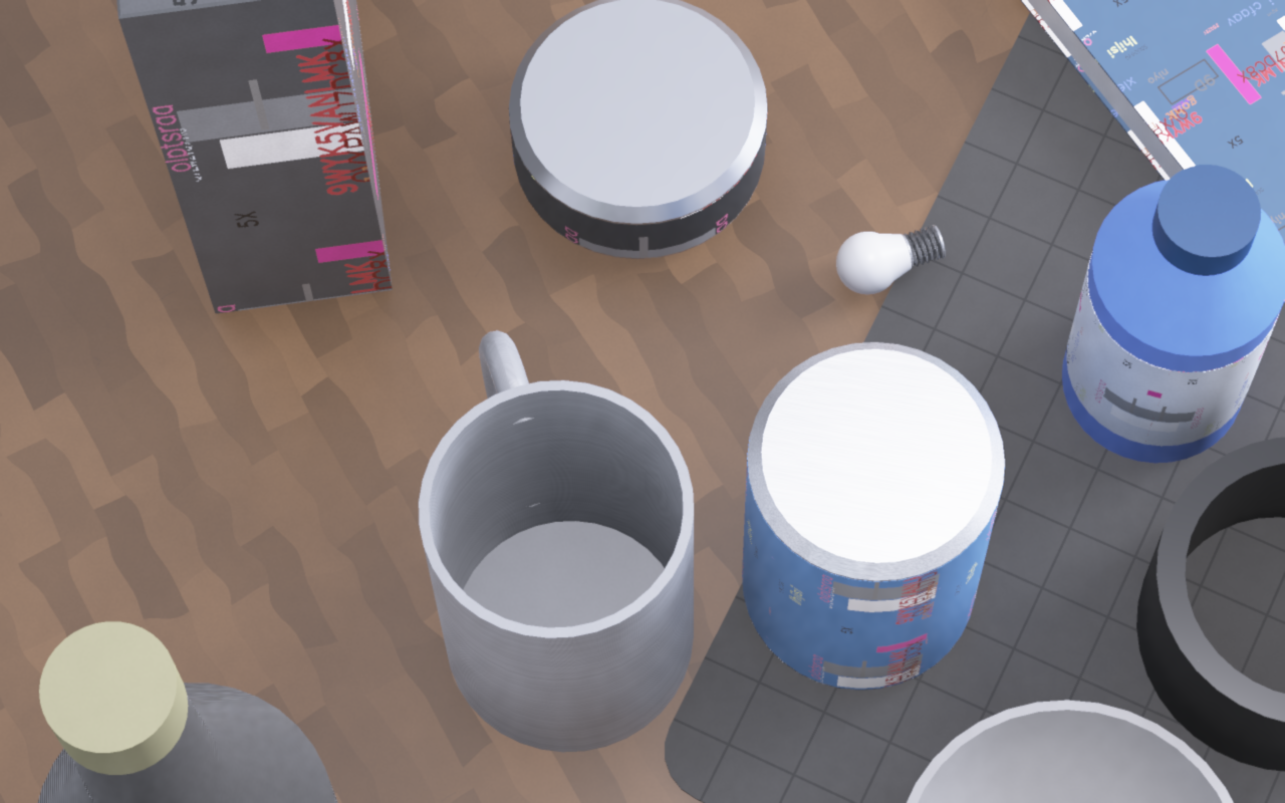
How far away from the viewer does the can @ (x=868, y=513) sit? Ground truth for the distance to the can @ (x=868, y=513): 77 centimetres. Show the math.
Depth ≈ 77.0 cm (from the question)
So the depth is 77.0 cm.
